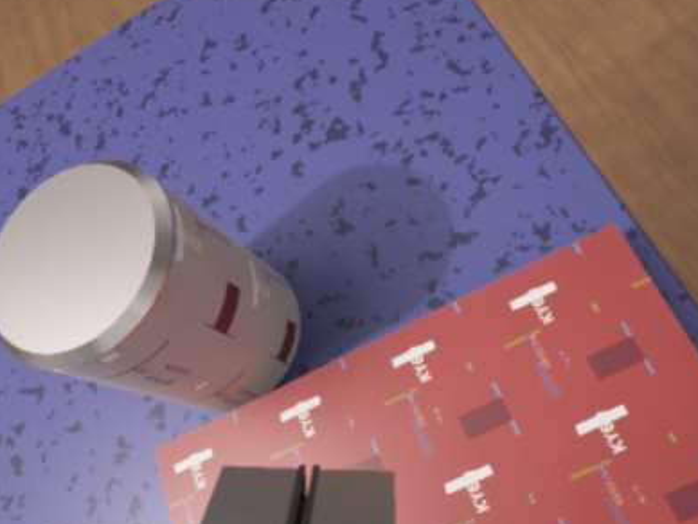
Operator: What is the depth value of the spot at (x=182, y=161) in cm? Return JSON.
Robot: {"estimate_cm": 35.6}
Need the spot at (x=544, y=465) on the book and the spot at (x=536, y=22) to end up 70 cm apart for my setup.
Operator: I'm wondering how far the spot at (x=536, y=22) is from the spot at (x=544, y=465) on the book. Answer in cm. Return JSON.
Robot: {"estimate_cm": 116.8}
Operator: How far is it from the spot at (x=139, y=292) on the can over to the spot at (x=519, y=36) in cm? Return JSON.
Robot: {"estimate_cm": 118.7}
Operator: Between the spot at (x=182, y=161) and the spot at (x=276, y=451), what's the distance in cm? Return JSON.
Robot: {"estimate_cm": 17.6}
